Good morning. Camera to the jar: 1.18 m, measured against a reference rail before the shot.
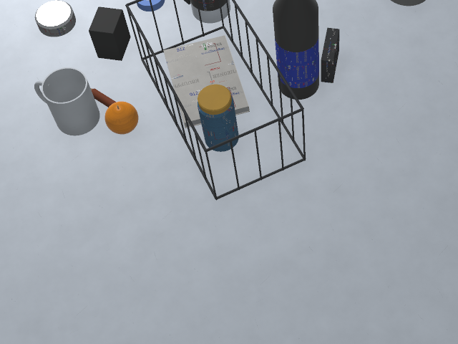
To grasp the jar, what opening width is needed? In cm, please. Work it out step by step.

Distance from the camera = 118.0 cm, as given
Edges: (200, 118), (234, 110)
Apparent size = √((234 - 200)² + (118 - 110)²) = 35 px
Focal length ≈ 850 px
Real size = distance from the camera × apparent size / focal length = 118.0 × 35 / 850 = 4.9 cm
